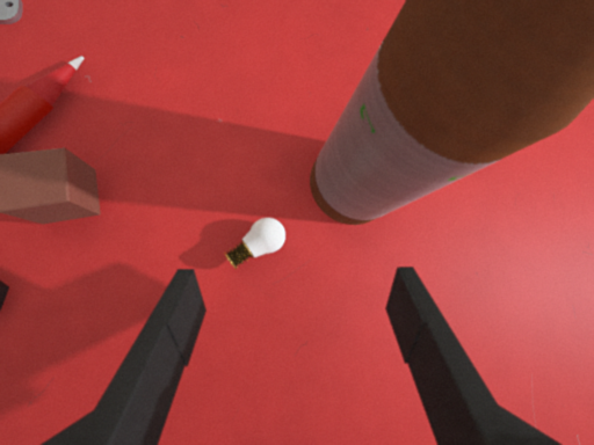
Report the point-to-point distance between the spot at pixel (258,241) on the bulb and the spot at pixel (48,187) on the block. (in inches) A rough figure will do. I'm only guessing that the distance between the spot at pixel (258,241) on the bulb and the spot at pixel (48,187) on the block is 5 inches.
4 inches.
